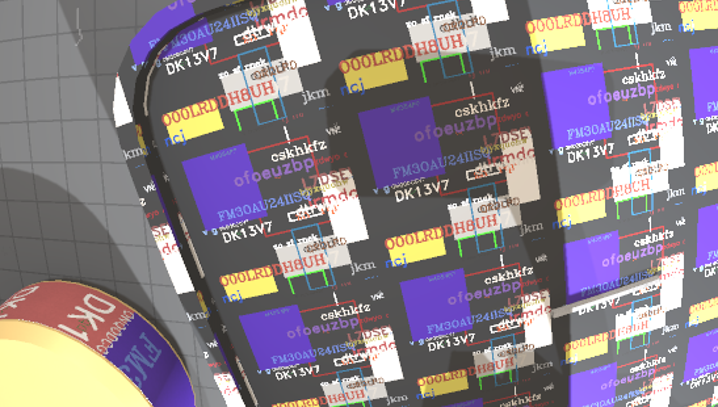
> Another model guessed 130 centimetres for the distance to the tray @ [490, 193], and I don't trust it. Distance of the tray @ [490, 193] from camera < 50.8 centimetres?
yes
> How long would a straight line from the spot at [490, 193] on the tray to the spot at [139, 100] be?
9.8 centimetres
